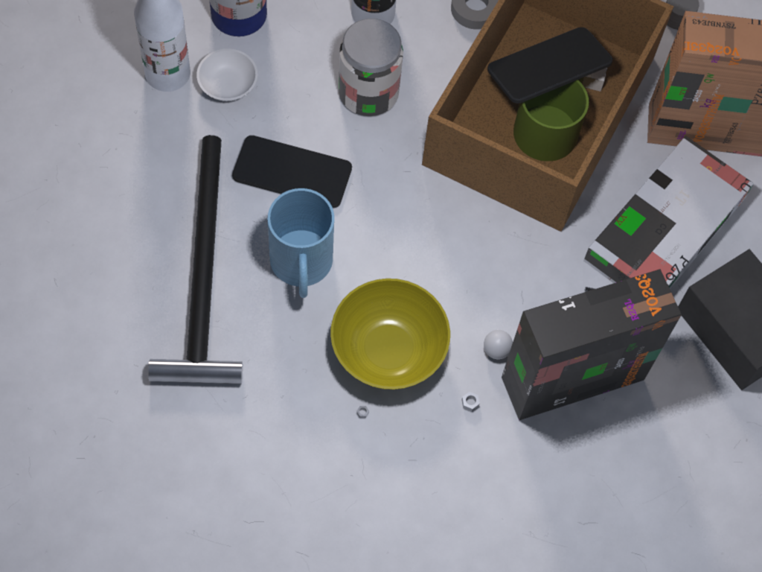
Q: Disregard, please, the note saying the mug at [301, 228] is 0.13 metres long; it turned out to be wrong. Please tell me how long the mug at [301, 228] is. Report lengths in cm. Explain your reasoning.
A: Distance ~ 177.1 cm
Endpoints: (301, 188), (301, 296)
Apparent span = 296 - 188 = 108 px
Focal length ~ 1480 px
Physical span = distance * apparent span / focal length = 177.1 * 108 / 1480 = 12.9 cm
